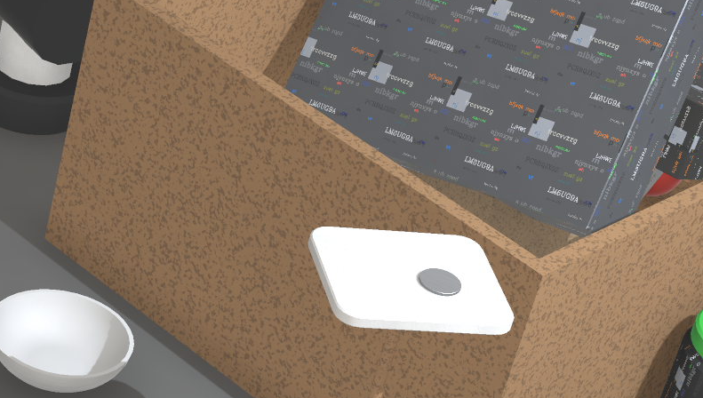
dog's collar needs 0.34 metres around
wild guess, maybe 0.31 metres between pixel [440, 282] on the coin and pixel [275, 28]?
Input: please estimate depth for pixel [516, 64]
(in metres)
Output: Close to 1.74 metres.
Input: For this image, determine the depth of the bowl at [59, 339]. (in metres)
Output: Maybe 1.68 metres.
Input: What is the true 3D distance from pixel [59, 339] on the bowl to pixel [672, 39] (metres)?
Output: I get 0.47 metres.
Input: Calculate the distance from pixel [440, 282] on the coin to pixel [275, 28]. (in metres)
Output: ~0.49 metres
